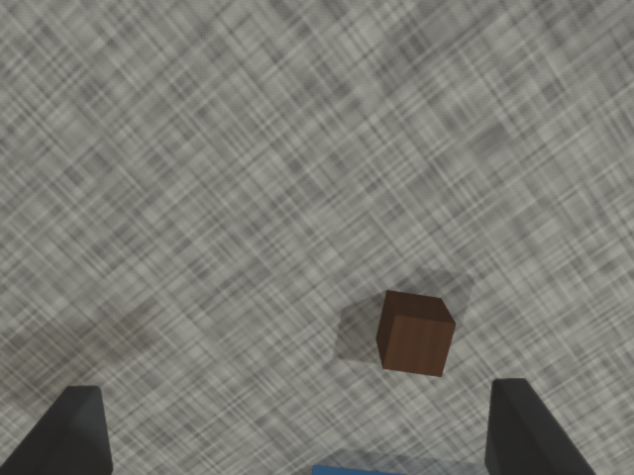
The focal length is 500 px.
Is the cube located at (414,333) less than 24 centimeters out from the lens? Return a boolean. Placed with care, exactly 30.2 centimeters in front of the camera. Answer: false
